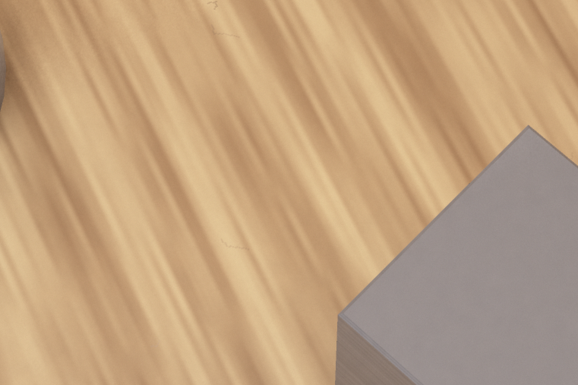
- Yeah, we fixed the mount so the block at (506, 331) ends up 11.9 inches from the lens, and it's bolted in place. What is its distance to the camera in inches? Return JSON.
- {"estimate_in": 11.9}
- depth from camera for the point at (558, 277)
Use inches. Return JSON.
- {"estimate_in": 12}
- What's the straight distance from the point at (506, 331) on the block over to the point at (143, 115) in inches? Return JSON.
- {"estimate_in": 3.8}
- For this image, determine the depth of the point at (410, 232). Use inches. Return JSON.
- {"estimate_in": 14.3}
